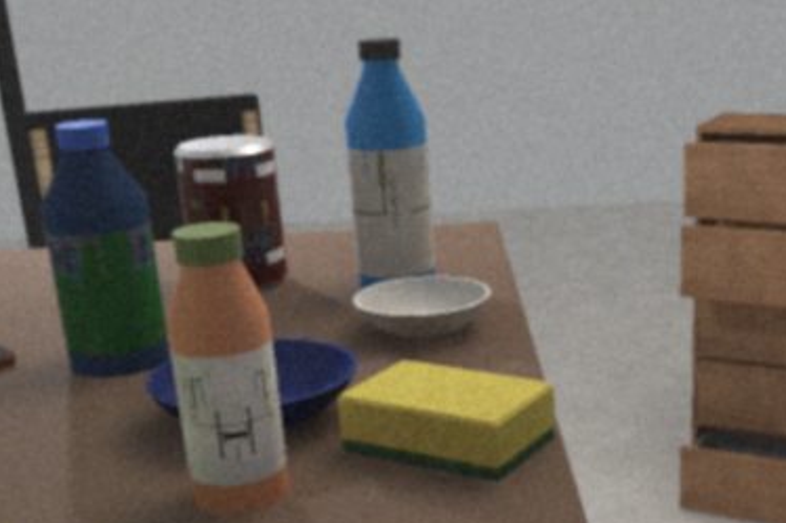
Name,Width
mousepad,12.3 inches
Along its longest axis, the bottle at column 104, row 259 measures 6.1 inches.
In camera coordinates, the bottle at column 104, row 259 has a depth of 29.4 inches.
